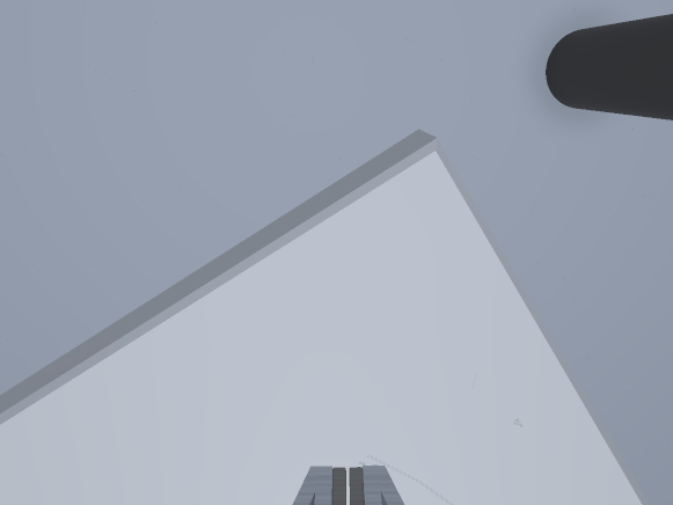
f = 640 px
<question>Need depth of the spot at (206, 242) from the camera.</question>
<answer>31.1 inches.</answer>
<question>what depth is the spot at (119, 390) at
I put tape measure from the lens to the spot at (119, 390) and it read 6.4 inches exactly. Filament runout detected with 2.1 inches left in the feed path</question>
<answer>6.4 inches.</answer>
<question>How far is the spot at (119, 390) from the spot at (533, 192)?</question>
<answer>27.7 inches.</answer>
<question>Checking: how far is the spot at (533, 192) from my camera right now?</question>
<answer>31.1 inches.</answer>
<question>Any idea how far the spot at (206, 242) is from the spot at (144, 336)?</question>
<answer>25.3 inches.</answer>
